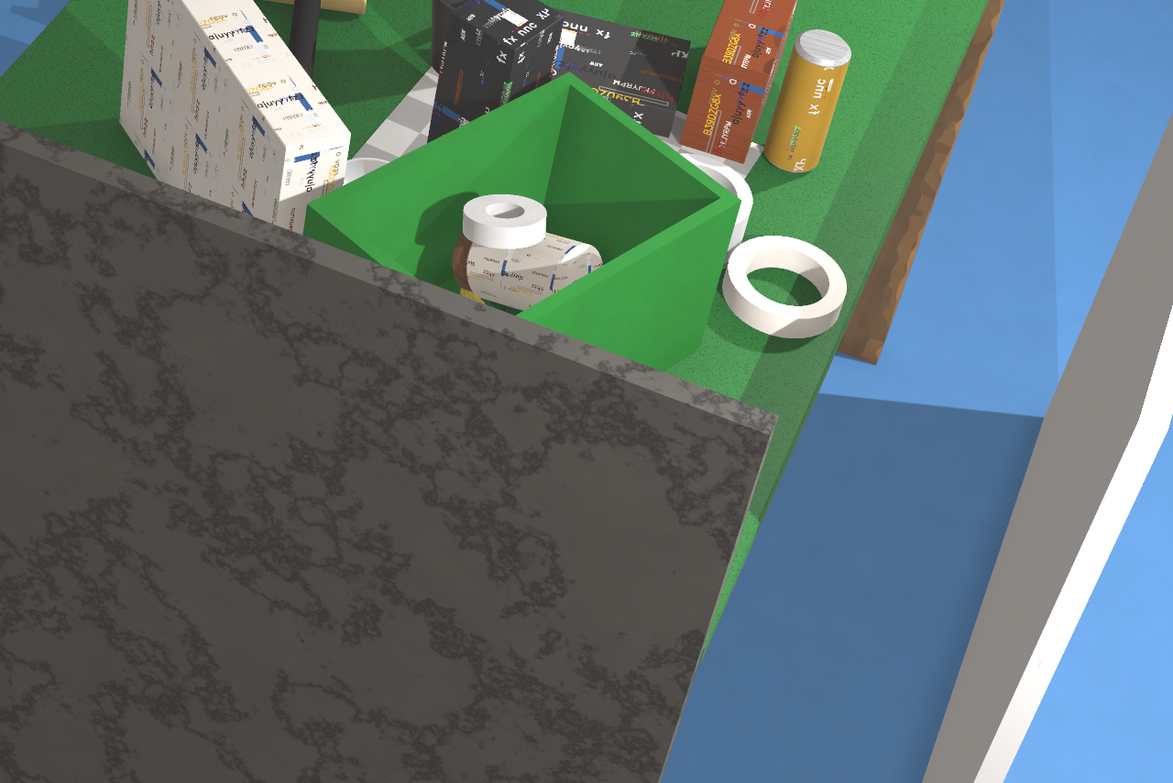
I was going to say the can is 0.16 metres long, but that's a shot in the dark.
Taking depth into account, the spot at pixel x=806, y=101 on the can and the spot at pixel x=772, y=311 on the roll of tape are 0.23 metres apart.
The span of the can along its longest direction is 0.14 metres.
